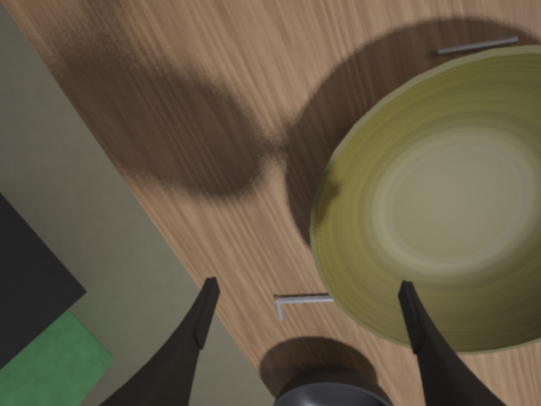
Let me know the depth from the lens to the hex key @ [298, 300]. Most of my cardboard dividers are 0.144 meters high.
Depth: 0.234 meters.

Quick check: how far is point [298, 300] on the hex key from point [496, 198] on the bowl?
0.16 meters or so.

